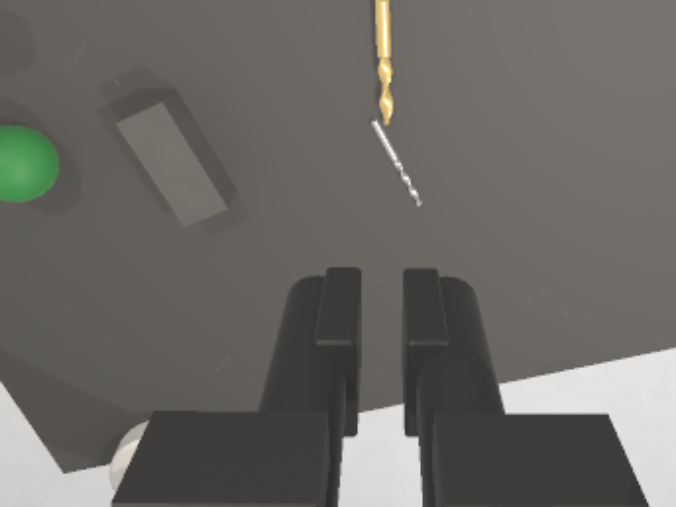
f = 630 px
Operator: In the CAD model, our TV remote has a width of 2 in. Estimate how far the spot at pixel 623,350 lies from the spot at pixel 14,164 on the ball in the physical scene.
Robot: 16 in
